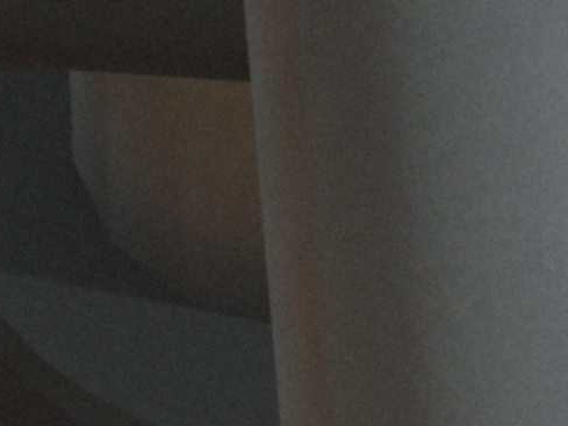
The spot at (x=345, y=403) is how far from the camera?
47.2 centimetres
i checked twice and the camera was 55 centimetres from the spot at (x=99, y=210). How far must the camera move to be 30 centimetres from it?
25 centimetres
